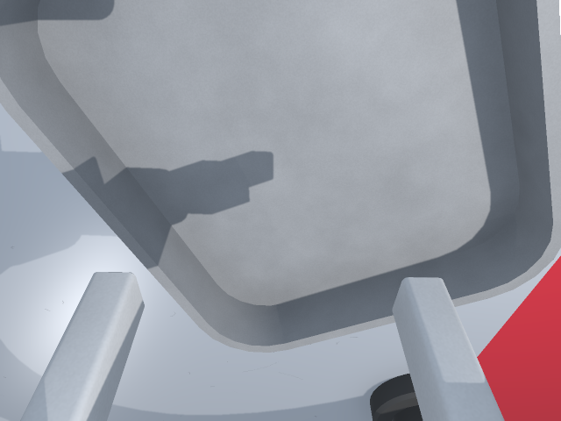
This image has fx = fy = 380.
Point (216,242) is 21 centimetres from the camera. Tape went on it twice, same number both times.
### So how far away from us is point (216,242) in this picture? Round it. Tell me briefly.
Point (216,242) has a depth from the camera of 21 centimetres.

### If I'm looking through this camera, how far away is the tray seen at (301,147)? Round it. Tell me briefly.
The range from the camera to the tray seen at (301,147) is 18 centimetres.

